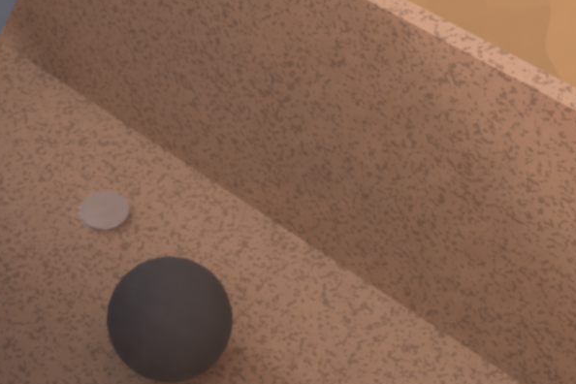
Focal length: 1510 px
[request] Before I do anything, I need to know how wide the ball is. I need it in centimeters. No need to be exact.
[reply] 4 cm.
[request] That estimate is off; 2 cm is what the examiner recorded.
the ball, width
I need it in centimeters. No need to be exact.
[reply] 2 cm.
